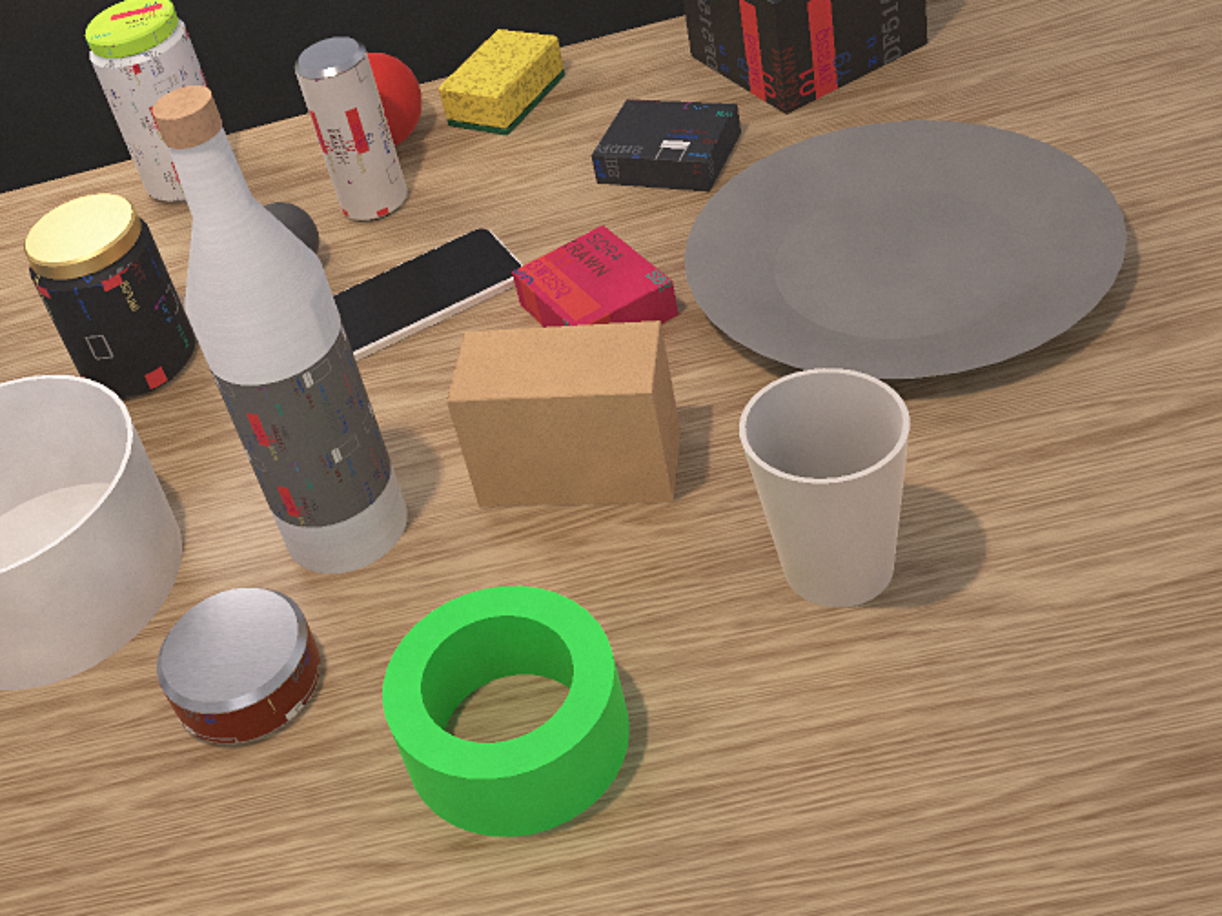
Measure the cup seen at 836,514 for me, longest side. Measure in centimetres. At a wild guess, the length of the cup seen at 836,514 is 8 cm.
approximately 12 cm
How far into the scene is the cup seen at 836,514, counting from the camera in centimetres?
approximately 74 cm
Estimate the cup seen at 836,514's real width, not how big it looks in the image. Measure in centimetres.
approximately 7 cm
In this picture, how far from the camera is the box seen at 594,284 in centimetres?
approximately 100 cm
